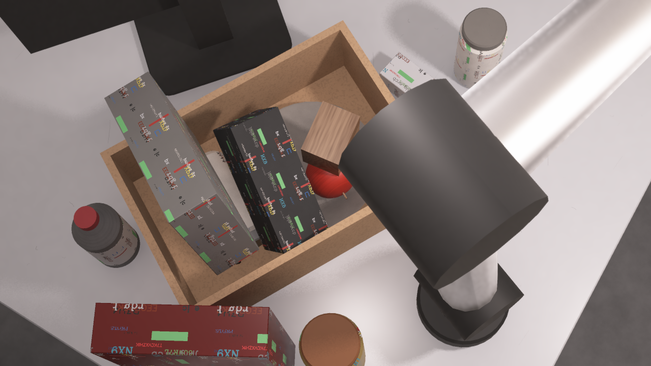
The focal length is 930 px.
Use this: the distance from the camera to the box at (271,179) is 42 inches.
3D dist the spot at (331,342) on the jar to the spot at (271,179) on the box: 7.8 inches.
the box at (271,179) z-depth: 42 inches.
